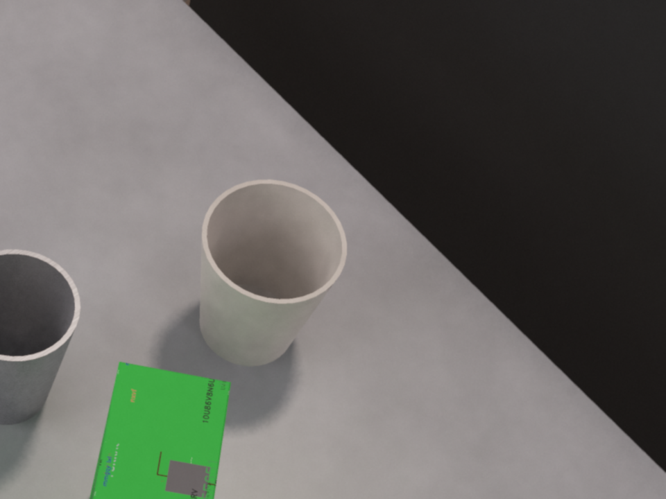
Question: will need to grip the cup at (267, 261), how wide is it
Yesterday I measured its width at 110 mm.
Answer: 110 mm

